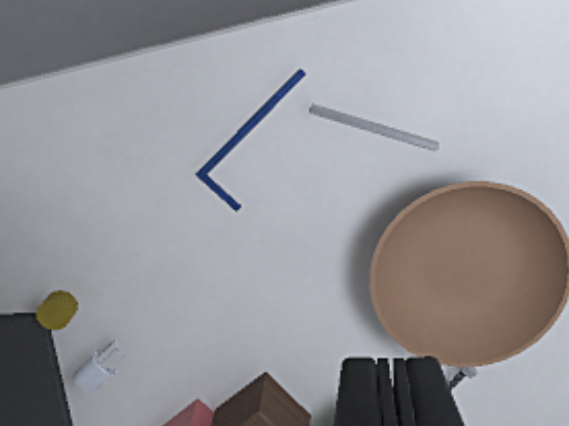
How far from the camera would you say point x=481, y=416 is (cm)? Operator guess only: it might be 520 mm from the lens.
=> 43.7
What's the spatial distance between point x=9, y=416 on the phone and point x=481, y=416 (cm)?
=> 29.8
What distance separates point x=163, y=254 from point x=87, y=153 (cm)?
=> 7.1
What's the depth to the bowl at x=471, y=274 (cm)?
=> 39.9
